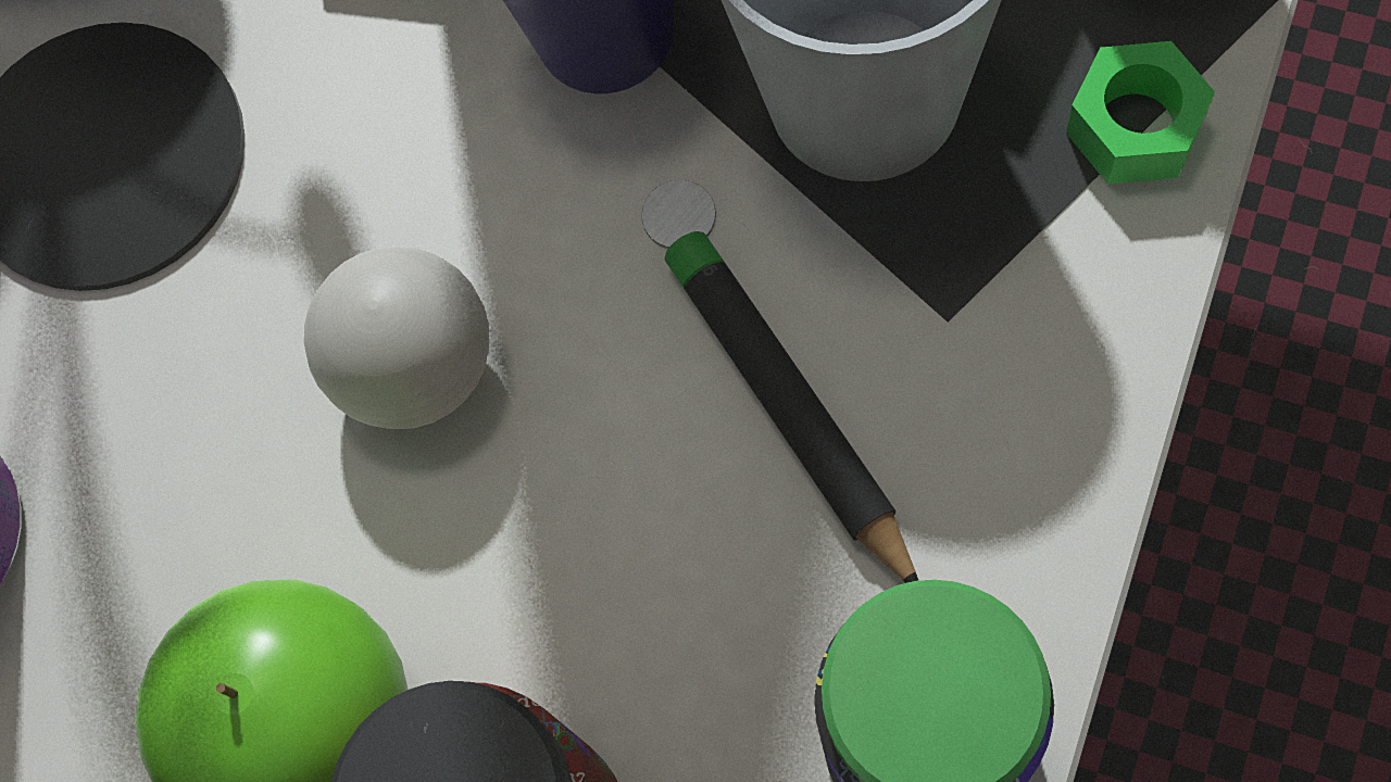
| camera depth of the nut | 0.583 metres. |
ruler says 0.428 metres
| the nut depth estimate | 0.428 metres. |
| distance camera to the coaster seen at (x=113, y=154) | 0.456 metres. |
